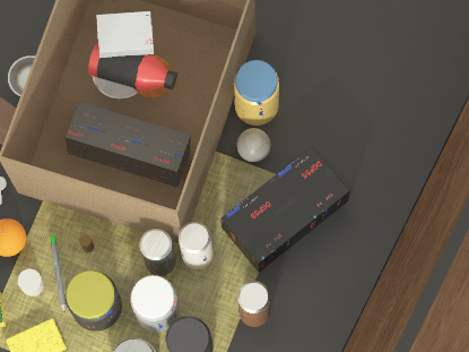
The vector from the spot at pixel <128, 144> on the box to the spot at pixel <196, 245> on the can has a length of 0.2 metres.
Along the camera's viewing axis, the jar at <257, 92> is 2.8 metres out.
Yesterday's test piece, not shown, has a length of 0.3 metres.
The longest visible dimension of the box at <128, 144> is 0.2 metres.
